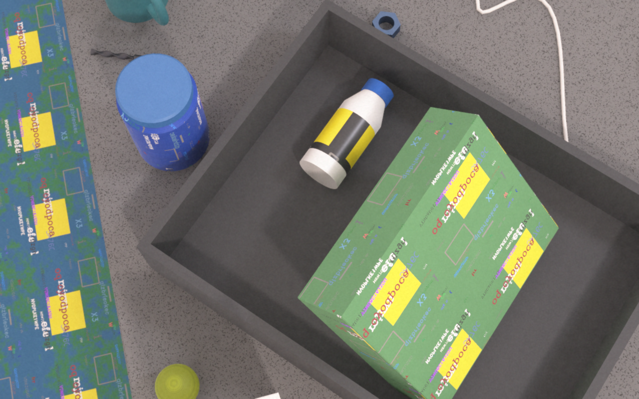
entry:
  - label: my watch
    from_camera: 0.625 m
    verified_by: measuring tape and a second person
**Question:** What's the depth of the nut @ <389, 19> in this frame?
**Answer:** About 0.994 m.

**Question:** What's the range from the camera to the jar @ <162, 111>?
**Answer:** About 0.838 m.

